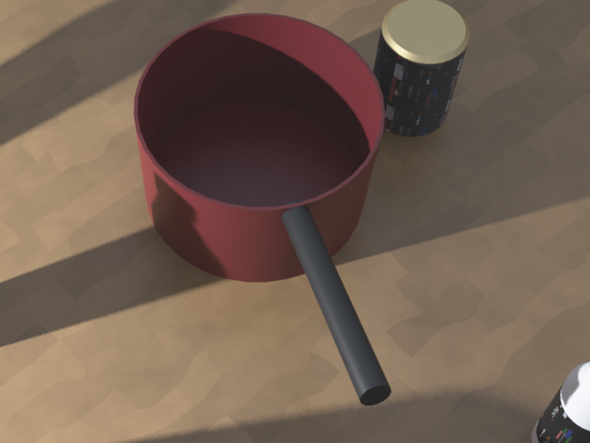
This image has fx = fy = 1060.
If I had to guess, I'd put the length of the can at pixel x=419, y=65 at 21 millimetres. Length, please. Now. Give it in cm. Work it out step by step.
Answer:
Depth ≈ 93.4 cm
Edges: (399, 136), (433, 0)
Apparent span = √((433 - 399)² + (136 - 0)²) = 140 px
Physical span = depth · apparent span / focal length = 93.4 · 140 / 1060 = 12.3 cm
